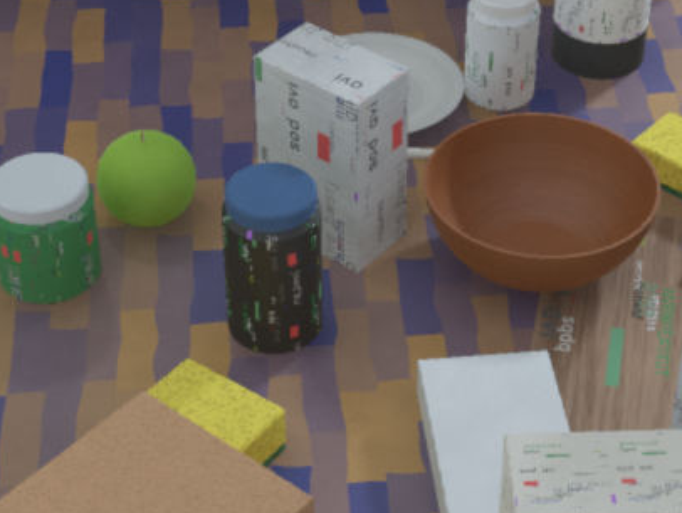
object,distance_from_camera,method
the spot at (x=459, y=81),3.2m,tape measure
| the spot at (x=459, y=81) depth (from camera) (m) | 3.2 |
